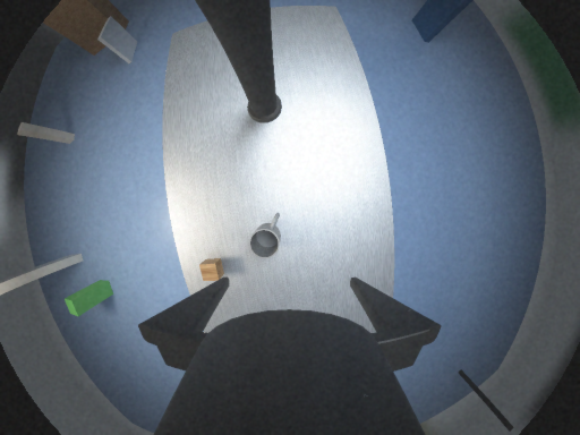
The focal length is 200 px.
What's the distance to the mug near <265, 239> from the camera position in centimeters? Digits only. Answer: 49.7
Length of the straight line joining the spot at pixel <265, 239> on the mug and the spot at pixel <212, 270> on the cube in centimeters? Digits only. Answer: 16
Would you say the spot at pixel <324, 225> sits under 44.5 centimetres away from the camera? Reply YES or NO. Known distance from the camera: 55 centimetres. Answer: NO.
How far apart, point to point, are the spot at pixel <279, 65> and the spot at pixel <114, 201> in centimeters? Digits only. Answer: 167.1
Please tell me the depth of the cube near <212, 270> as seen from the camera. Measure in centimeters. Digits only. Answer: 50.5
